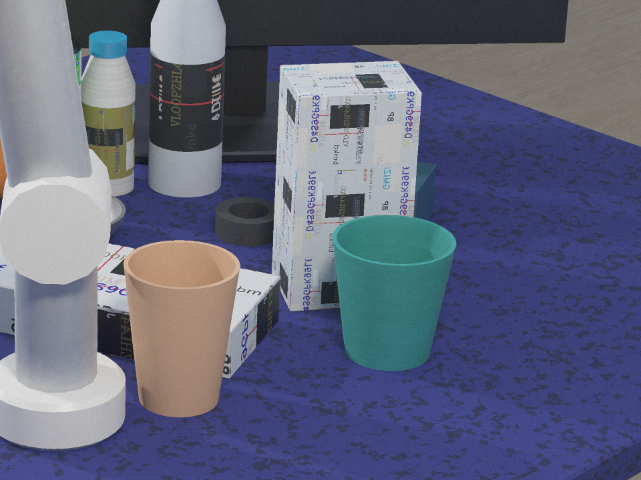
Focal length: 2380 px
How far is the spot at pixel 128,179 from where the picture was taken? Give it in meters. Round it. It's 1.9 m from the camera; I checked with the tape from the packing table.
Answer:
It's 1.9 m.
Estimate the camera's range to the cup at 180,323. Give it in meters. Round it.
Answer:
Depth: 1.5 m.
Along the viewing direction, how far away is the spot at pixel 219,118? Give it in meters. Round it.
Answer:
1.9 m.
